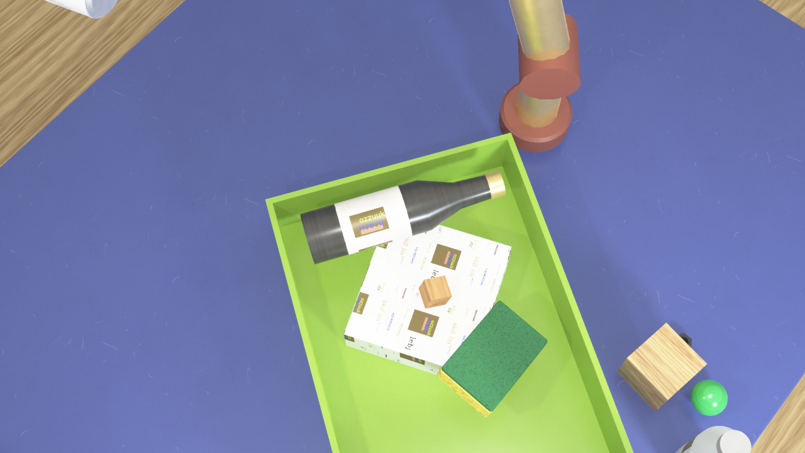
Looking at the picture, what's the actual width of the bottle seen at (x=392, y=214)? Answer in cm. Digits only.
5.8

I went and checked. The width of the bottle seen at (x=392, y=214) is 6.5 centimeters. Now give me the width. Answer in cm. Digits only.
6.5

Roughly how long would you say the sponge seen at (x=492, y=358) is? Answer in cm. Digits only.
12.5

